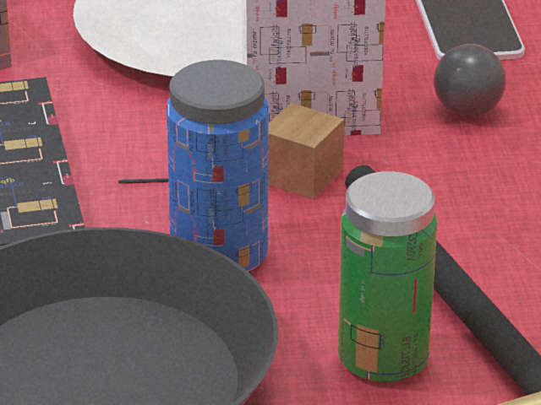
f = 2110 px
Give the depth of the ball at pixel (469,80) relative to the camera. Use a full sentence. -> The depth at the ball at pixel (469,80) is 1.65 m.
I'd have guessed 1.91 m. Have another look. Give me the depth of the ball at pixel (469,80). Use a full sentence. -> The depth of the ball at pixel (469,80) is 1.65 m.
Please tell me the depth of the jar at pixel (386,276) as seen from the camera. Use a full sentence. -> The z-distance from the camera to the jar at pixel (386,276) is 1.36 m.
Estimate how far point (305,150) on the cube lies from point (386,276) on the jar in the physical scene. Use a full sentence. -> The vector from point (386,276) on the jar to point (305,150) on the cube has a length of 0.24 m.
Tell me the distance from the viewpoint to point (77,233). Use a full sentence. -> Seen from the camera, point (77,233) lies at a depth of 1.48 m.
